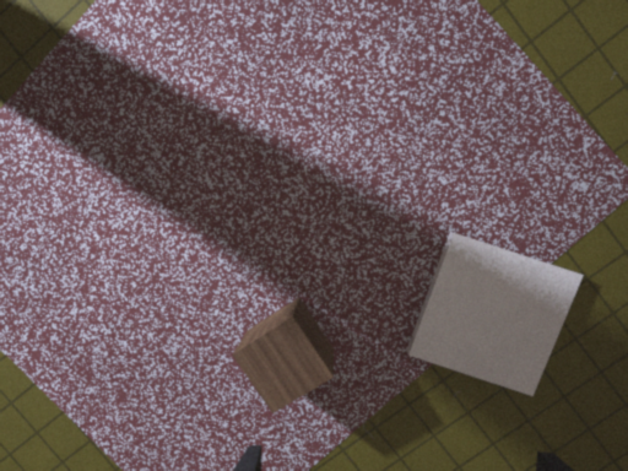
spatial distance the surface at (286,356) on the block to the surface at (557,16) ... 8.4 in
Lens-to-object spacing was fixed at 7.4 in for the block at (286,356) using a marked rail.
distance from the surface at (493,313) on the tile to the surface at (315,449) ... 4.9 in
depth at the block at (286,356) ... 7.4 in
